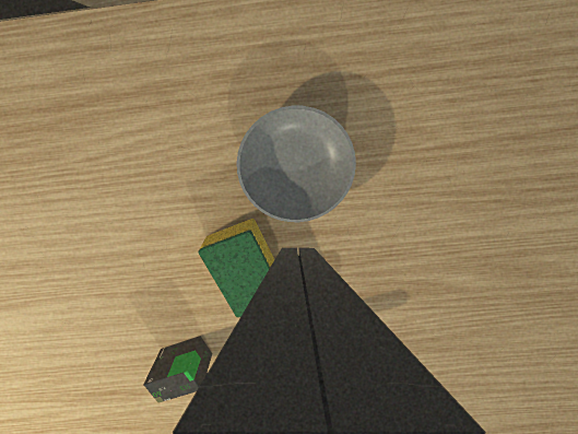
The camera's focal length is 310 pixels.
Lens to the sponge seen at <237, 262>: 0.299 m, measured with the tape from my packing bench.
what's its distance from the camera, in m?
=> Using the given value, 0.299 m.
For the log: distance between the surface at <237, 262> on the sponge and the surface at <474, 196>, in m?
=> Straight line: 0.24 m.
